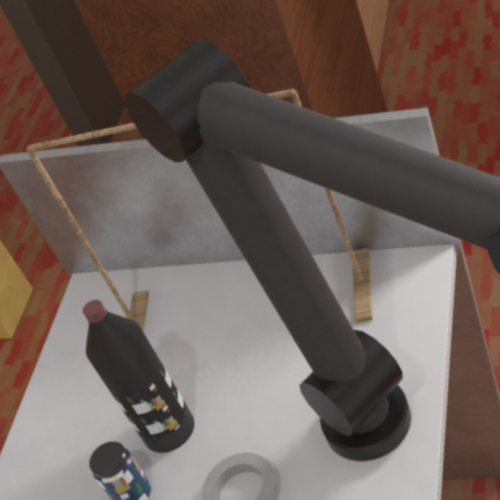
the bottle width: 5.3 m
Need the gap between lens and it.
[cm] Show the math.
5.3 m can't be right, so I'll go by the picture.
True span: about 8.5 cm
Endpoints: (109, 391), (158, 358)
Span in the image = sqrt((158 - 109)^2 + (391 - 358)^2) = 59 px
Focal length: about 1060 px
Depth = focal length * true span / span in the image = 1060 * 8.5 / 59 = 152.7 cm
